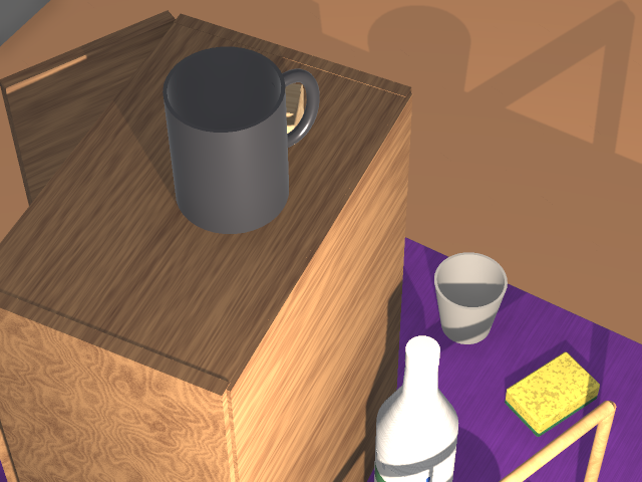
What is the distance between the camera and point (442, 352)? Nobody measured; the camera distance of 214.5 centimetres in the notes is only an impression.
I'd estimate 166.1 centimetres.
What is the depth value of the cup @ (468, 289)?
Roughly 168.3 centimetres from the viewpoint.
